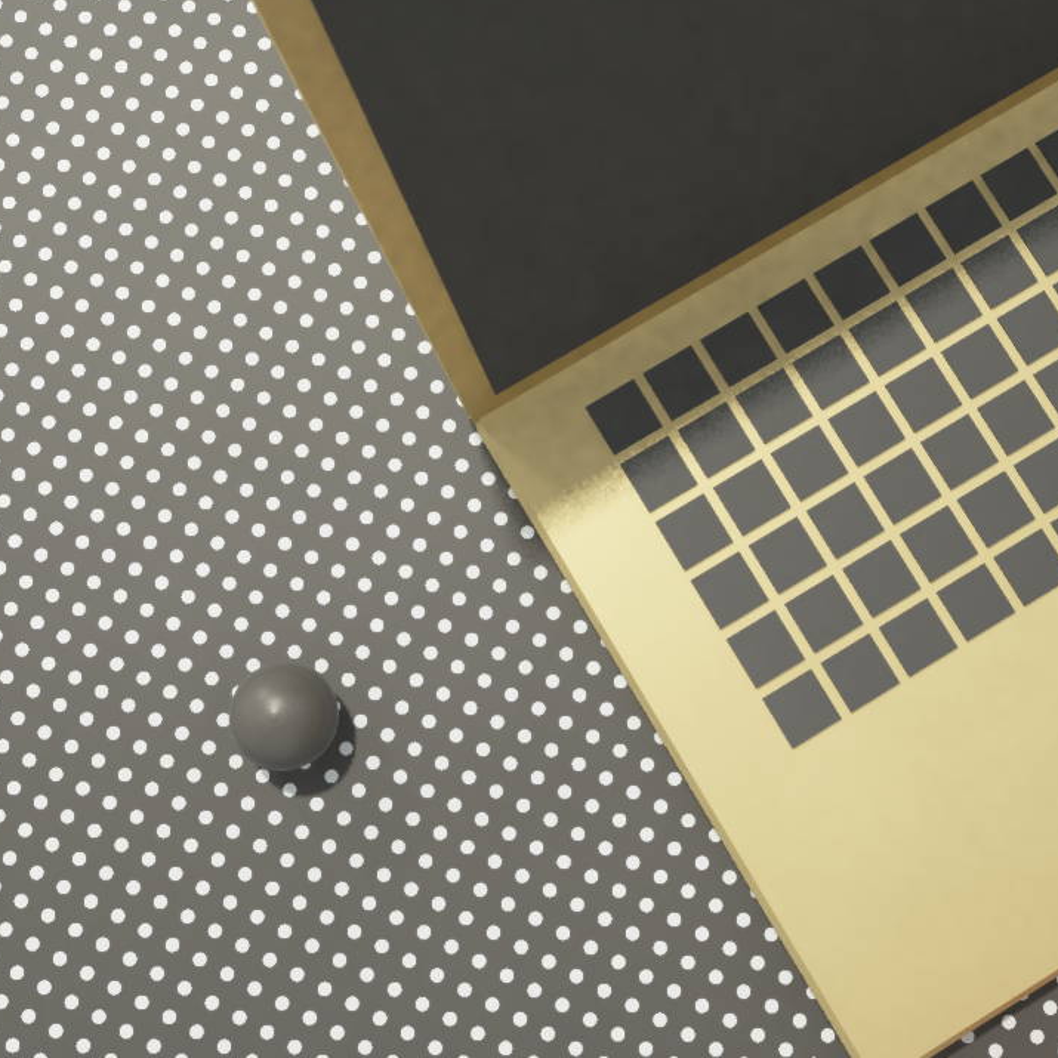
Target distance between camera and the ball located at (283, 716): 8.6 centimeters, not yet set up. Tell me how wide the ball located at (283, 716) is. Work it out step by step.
Distance ≈ 43.4 cm
Edges: (230, 716), (338, 716)
Span in the image = 338 - 230 = 108 px
Focal length ≈ 1620 px
Actual span = distance * span in the image / focal length = 43.4 * 108 / 1620 = 2.9 cm
